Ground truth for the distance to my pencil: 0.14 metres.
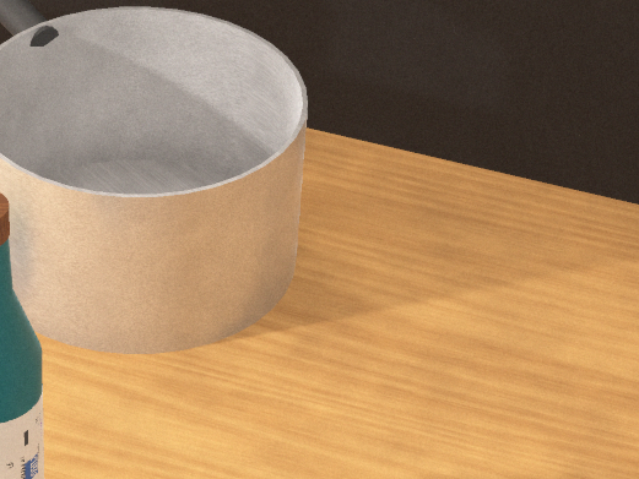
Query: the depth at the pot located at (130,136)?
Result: The depth is 1.9 metres.
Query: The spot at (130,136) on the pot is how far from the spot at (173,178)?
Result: Somewhere around 0.04 metres.
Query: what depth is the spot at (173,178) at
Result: About 1.9 metres from the camera.
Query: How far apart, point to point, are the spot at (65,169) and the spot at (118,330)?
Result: Roughly 0.18 metres.
